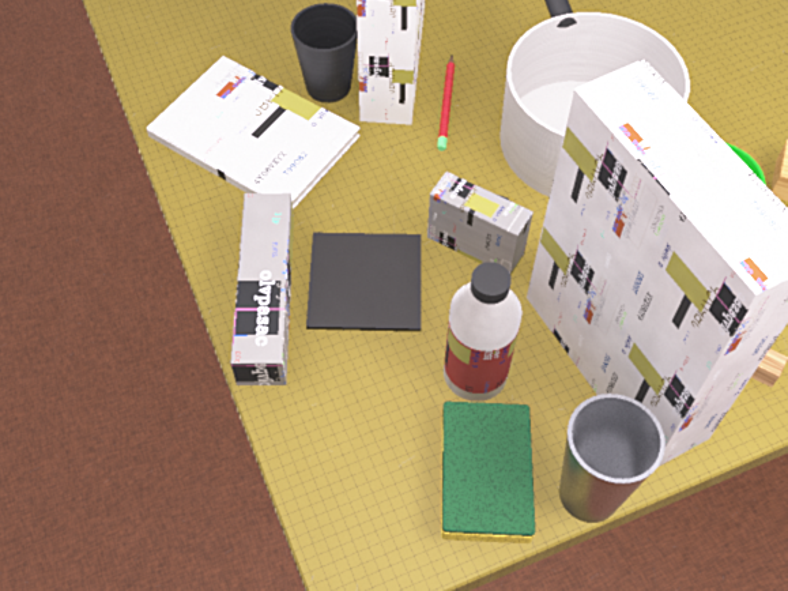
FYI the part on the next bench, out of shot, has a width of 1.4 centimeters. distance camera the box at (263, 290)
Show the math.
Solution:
Real size ≈ 4.7 cm
Edges: (237, 288), (290, 290)
Apparent size = √((290 − 237)² + (290 − 288)²) = 53 px
Focal length ≈ 1000 px
Distance = focal length × real size ÷ apparent size = 1000 × 4.7 ÷ 53 = 88.7 cm
